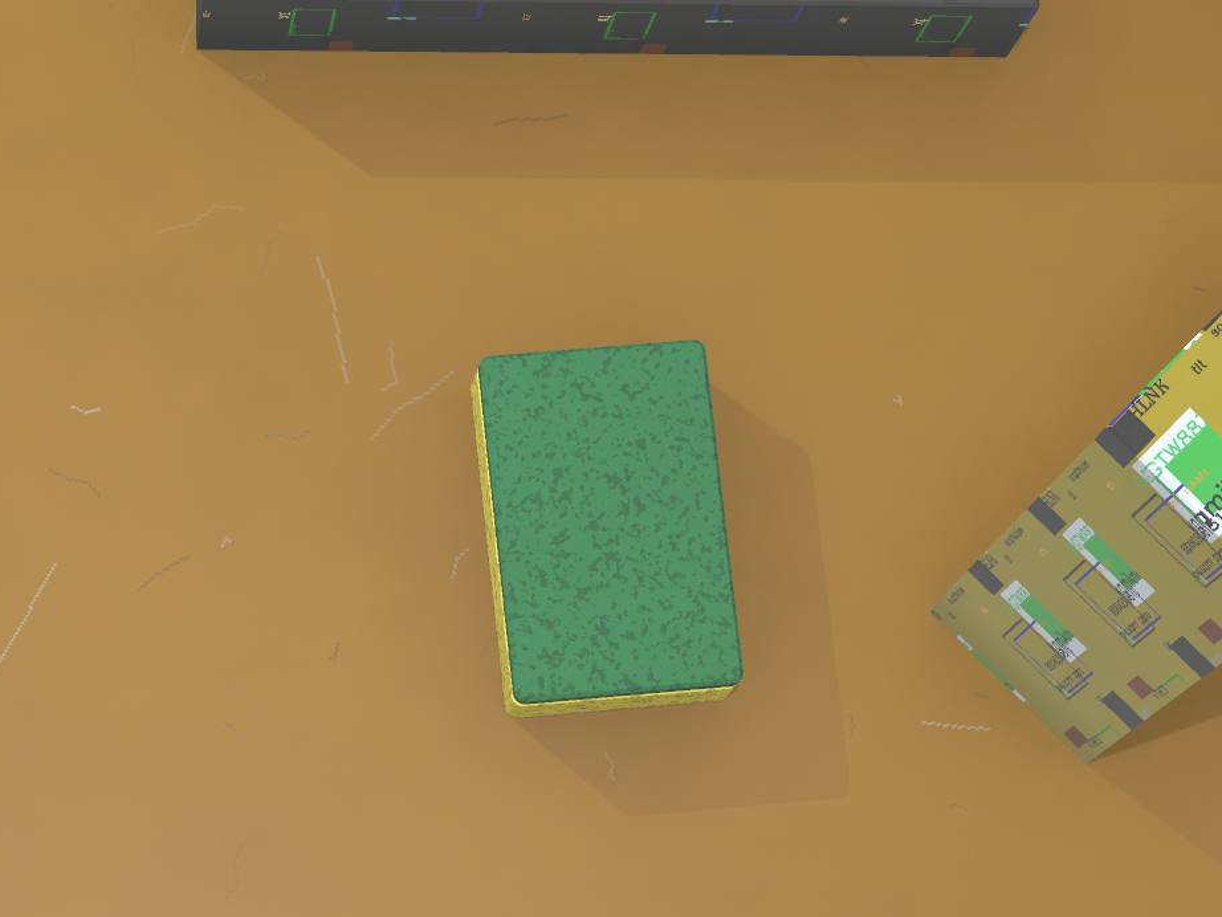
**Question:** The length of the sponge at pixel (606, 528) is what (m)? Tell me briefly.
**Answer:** About 0.09 metres, I think.

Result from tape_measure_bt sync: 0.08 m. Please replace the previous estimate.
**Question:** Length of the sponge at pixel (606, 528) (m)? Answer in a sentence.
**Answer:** The stated value is 0.08 metres.

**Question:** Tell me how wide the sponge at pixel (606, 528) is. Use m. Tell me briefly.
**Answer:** 0.05 metres wide.

